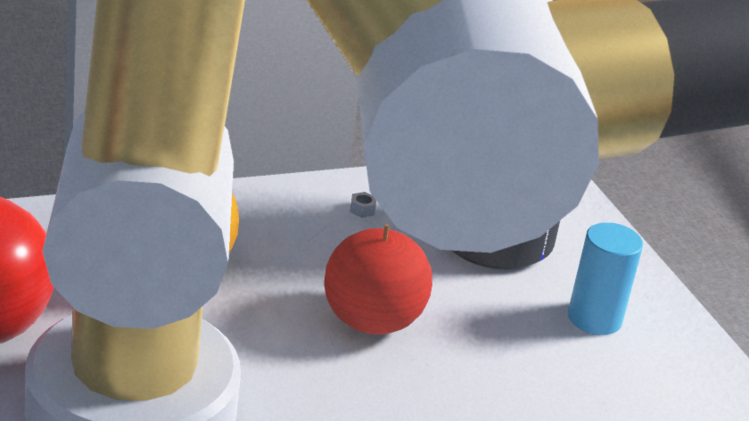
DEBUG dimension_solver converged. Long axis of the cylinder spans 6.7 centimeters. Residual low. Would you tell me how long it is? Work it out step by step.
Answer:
Physical size ~ 6.7 cm (from the question)
So the length is 6.7 cm.
